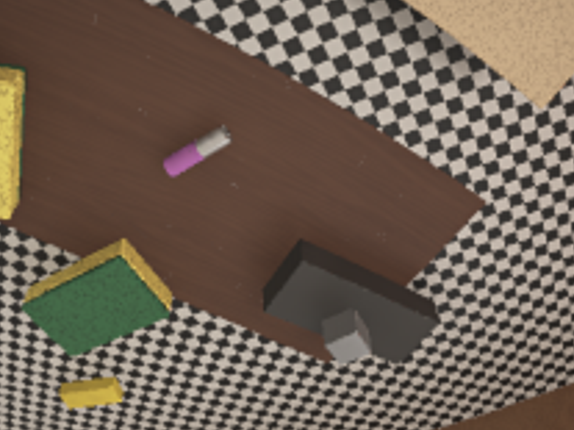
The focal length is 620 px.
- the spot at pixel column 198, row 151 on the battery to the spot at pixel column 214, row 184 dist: 4 cm
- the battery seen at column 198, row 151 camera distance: 42 cm
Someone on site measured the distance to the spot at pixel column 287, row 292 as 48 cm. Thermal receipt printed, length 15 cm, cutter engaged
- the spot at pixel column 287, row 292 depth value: 48 cm
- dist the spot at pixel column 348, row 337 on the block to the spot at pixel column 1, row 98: 31 cm
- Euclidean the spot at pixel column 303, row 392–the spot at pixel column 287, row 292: 16 cm
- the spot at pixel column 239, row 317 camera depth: 53 cm
